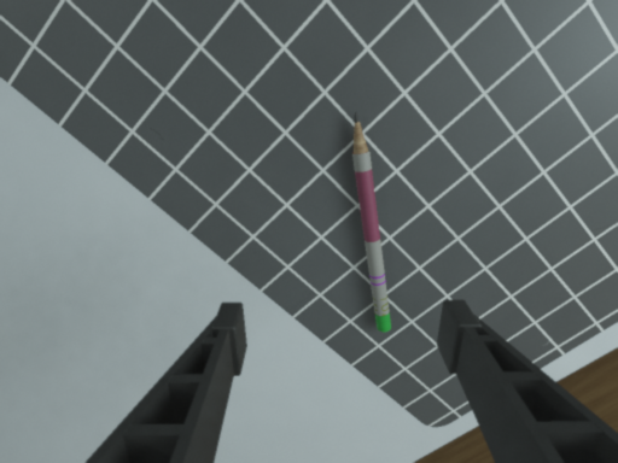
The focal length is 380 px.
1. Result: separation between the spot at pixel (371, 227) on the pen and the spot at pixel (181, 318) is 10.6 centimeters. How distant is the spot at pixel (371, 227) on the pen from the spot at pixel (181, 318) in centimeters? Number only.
10.6
